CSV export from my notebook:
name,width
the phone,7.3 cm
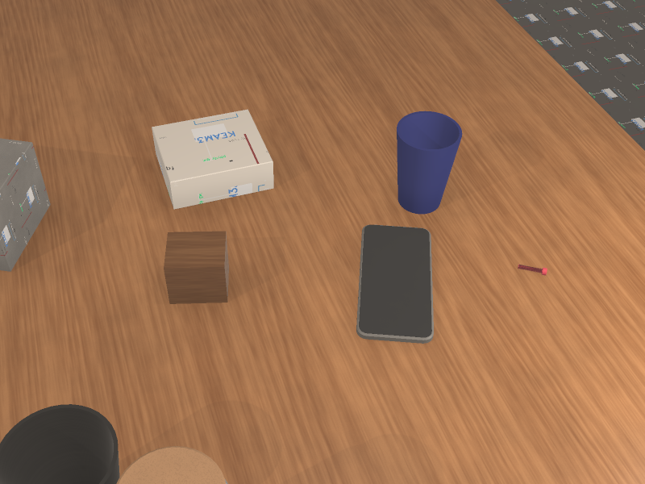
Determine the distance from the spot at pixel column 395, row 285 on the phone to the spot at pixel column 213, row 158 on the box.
approximately 25.2 cm
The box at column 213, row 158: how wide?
approximately 11.9 cm
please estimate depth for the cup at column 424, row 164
approximately 83.3 cm
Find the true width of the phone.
7.3 cm
